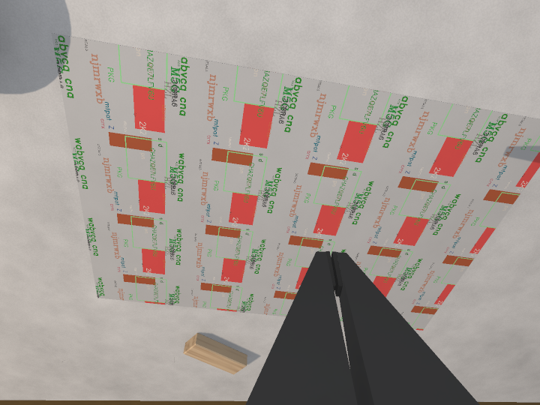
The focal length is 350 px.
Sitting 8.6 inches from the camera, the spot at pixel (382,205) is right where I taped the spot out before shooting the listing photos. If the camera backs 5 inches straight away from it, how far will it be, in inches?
13.6 inches
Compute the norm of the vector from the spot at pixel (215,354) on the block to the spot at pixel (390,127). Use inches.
8.9 inches
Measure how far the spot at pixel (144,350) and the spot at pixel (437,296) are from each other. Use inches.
9.9 inches
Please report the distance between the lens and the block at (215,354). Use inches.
11.5 inches
